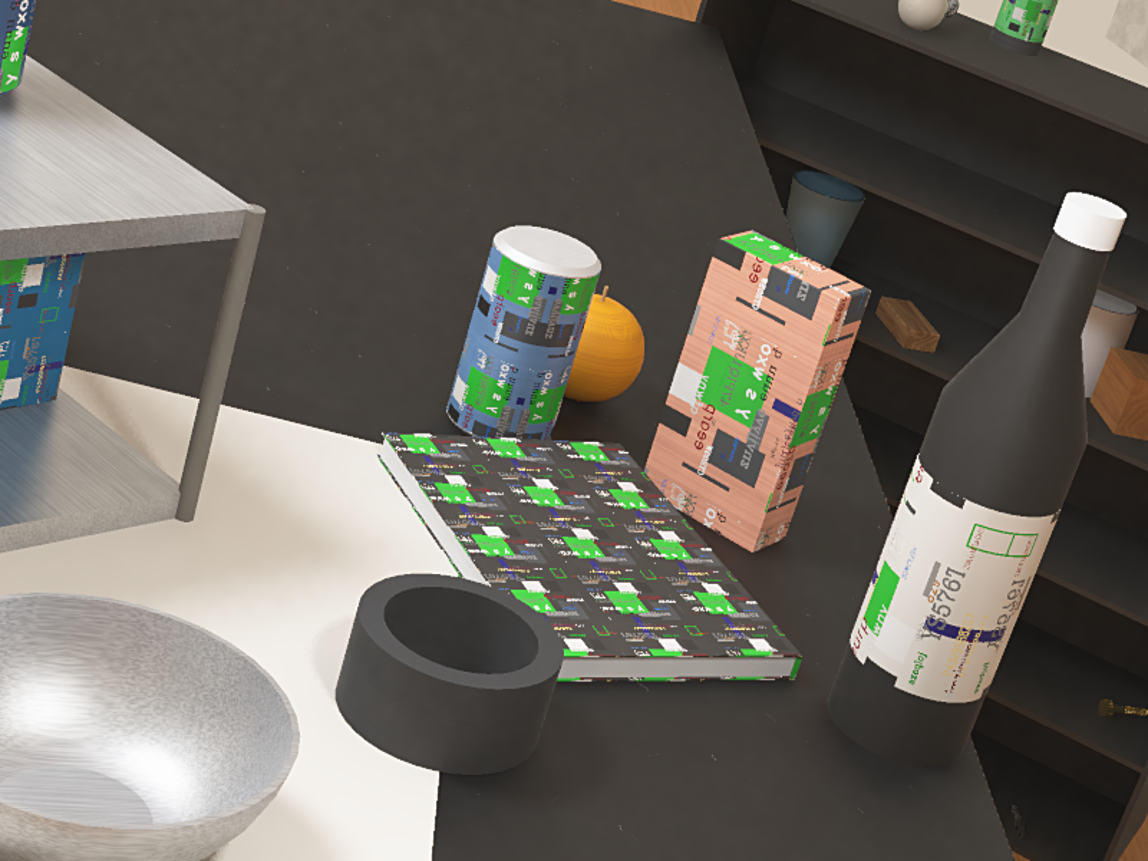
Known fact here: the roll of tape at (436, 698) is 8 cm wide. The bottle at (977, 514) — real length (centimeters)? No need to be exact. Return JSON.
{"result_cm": 25}
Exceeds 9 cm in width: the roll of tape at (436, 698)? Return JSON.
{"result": false}
